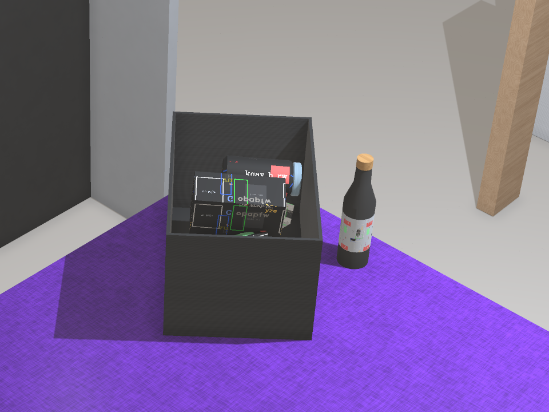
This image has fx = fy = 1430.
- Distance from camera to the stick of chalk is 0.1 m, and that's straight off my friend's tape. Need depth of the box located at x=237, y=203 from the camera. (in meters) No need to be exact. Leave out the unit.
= 2.4
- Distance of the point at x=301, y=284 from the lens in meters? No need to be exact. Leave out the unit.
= 2.4
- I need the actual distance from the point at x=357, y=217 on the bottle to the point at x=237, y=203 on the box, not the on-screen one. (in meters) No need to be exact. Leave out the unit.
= 0.3
